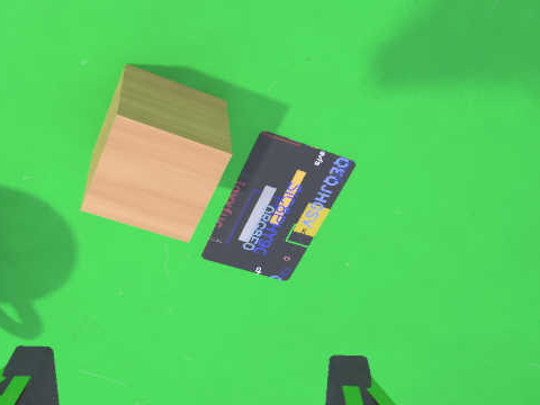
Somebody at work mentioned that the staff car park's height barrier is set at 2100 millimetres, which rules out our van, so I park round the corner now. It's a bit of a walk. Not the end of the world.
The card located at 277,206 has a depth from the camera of 364 millimetres.
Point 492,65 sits 331 millimetres from the camera.
